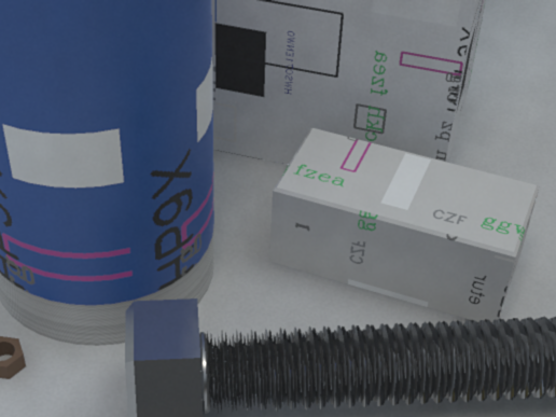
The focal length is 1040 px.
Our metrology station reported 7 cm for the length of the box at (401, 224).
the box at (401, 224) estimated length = 7 cm
